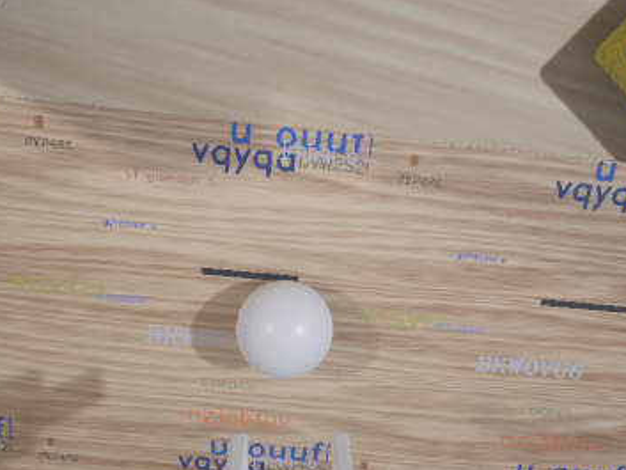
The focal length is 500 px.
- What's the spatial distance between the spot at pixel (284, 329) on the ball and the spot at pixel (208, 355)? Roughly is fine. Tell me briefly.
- Somewhere around 6 centimeters.
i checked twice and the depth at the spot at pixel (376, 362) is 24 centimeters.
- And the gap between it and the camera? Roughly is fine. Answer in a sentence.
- The camera is 24 centimeters from the spot at pixel (376, 362).
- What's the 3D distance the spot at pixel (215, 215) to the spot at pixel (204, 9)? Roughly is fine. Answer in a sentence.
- I get 8 centimeters.
